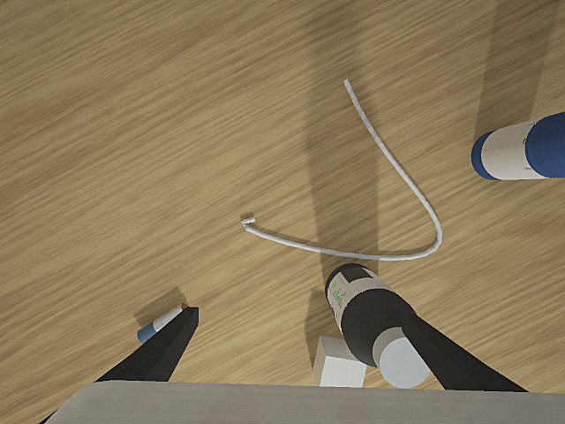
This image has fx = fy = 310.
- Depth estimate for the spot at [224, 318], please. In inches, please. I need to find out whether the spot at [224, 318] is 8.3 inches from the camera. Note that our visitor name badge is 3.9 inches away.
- 12 inches
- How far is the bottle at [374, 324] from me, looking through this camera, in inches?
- 7.7 inches
